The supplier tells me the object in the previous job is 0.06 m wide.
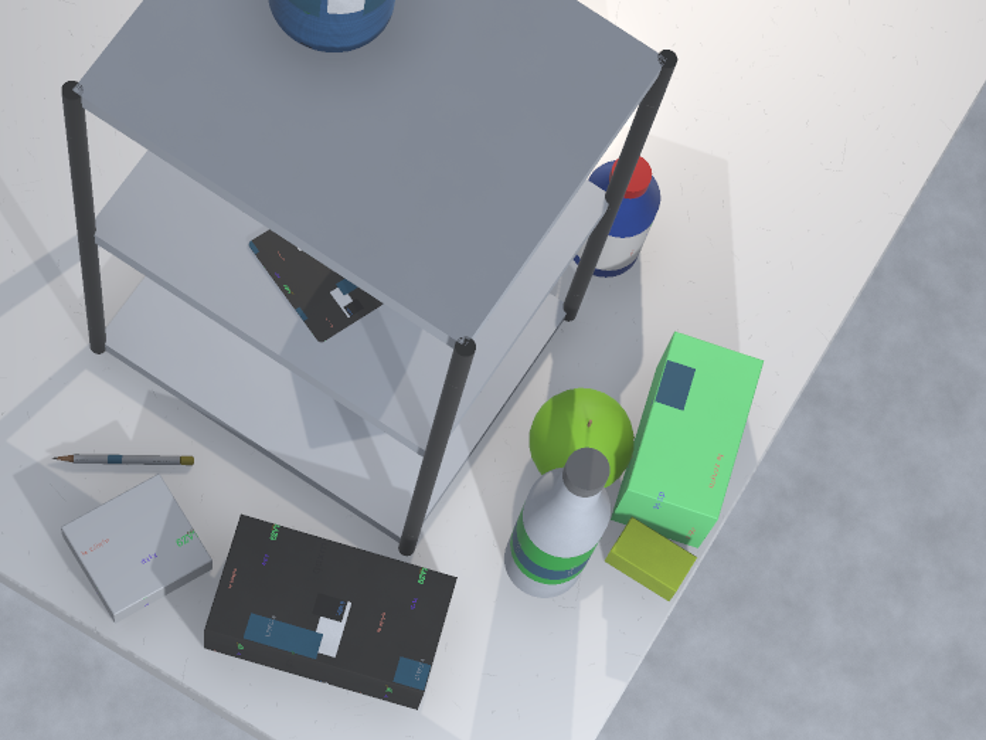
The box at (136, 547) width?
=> About 0.08 m.
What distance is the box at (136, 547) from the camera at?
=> Close to 1.89 m.
